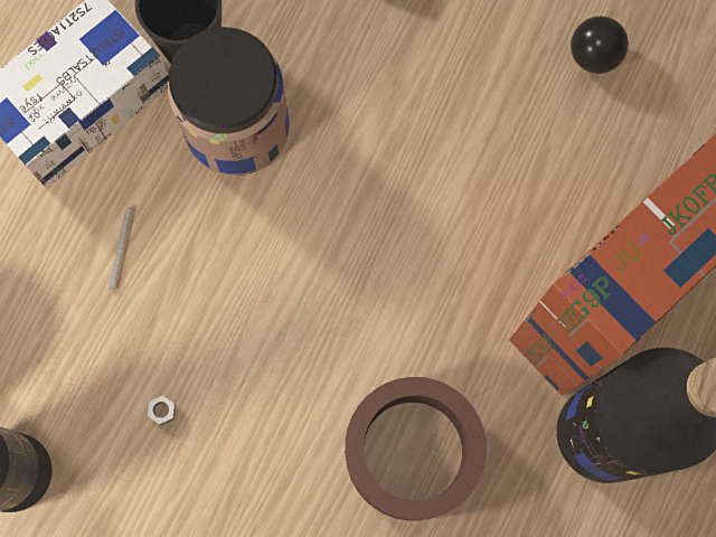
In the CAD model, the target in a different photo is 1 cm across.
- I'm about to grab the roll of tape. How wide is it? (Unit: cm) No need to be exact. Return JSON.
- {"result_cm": 10}
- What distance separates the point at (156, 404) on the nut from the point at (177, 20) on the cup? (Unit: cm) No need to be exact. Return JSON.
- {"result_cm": 31}
